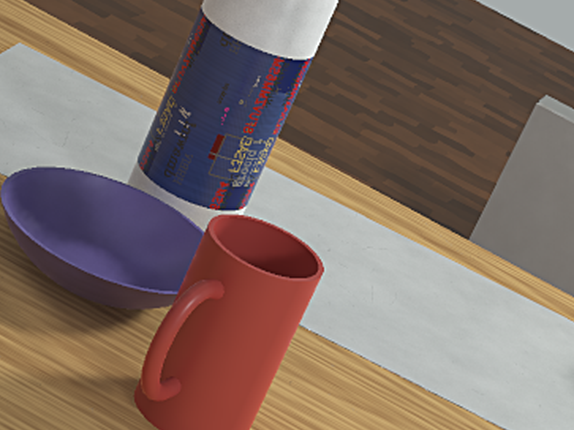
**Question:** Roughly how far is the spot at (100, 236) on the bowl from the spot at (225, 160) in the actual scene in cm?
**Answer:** 9 centimetres.

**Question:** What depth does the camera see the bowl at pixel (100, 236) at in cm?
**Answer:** 130.4 centimetres.

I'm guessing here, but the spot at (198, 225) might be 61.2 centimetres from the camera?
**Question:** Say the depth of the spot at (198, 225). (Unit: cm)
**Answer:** 132.4 centimetres.

